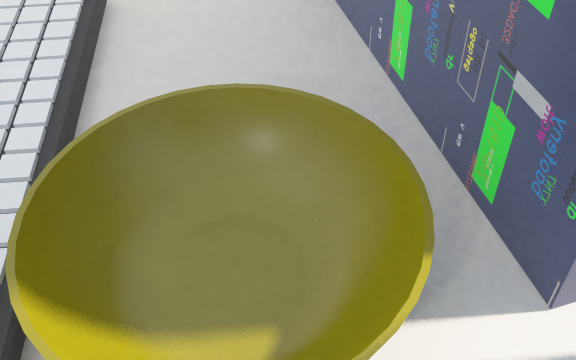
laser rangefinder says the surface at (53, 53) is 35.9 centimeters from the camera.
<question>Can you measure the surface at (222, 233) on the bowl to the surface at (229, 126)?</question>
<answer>5 centimeters</answer>
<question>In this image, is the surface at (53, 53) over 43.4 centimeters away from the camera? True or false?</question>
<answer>false</answer>
